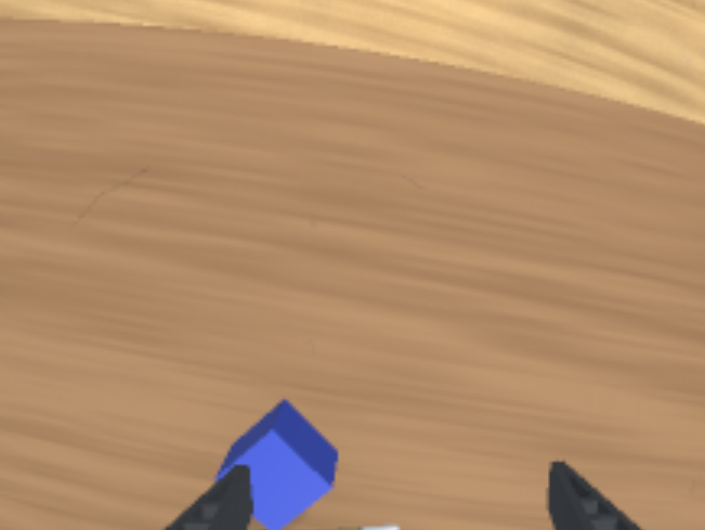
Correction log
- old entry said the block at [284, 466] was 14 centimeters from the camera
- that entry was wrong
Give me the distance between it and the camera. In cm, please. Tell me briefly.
Roughly 18.2 cm from the viewpoint.
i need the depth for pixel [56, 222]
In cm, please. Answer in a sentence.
Its depth is about 19.8 cm.
